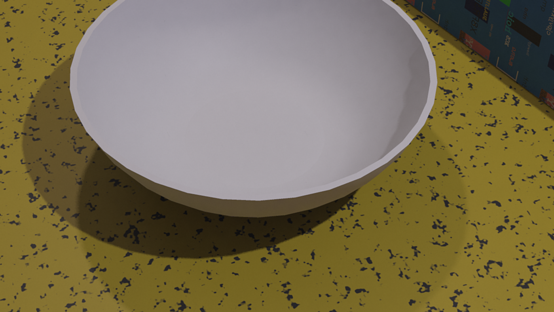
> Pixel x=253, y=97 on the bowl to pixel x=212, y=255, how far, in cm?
9.8 centimeters.
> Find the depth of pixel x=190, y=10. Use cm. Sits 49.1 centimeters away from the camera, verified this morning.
49.1 centimeters.
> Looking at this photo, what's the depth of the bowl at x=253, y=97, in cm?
48.7 centimeters.
